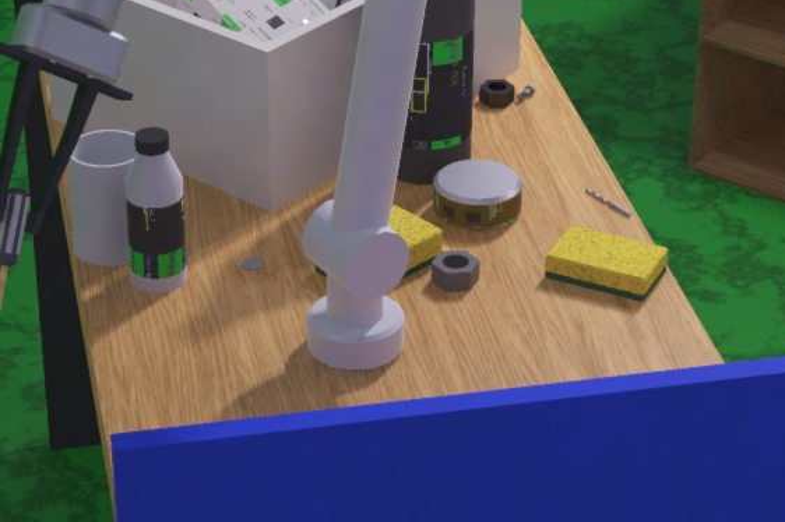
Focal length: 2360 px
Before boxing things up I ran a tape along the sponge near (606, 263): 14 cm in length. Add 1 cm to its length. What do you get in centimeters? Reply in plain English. That would be 15 cm.
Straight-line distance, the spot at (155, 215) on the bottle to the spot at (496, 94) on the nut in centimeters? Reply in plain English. 66 cm
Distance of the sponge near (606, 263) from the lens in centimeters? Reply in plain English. 291 cm.
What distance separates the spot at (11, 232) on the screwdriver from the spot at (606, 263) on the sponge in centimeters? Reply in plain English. 81 cm
